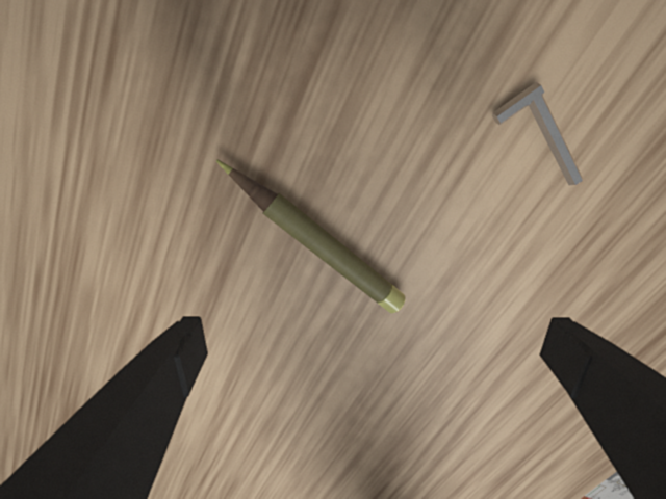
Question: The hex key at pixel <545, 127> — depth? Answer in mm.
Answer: 163 millimetres.

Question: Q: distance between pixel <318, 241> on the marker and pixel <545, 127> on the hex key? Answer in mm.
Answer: 119 millimetres.

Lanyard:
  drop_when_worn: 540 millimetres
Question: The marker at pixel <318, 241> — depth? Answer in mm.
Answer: 182 millimetres.

